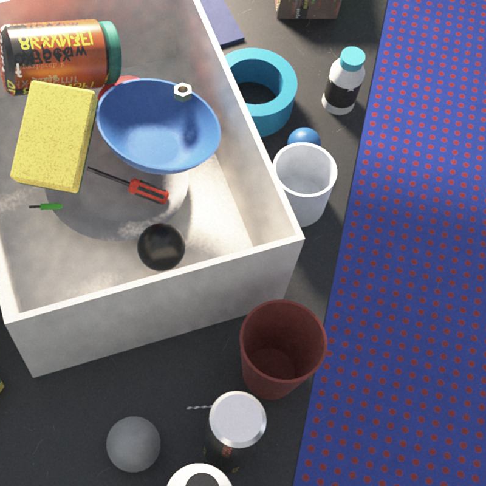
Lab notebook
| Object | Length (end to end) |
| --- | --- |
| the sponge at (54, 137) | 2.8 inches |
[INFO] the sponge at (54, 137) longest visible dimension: 2.8 inches
